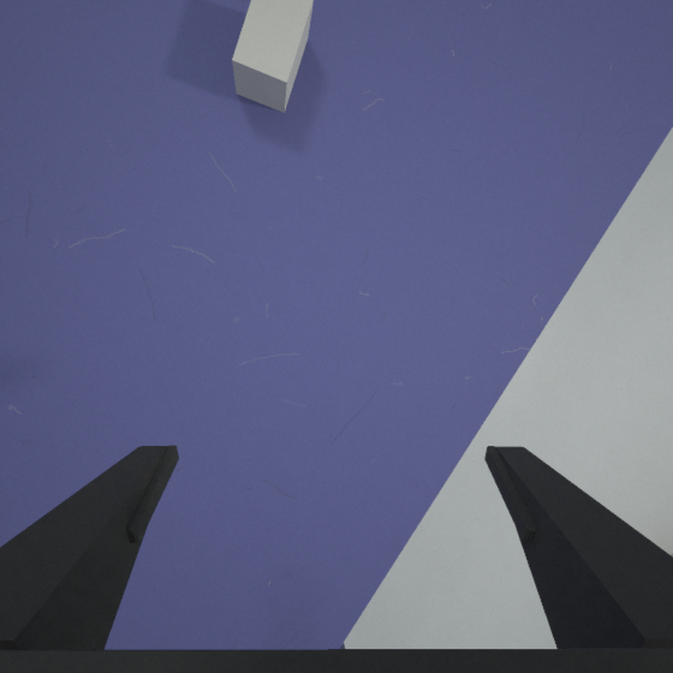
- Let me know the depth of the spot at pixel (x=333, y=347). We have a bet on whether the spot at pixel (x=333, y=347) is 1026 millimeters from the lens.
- Relative to the camera, the spot at pixel (x=333, y=347) sits at a depth of 226 millimeters.
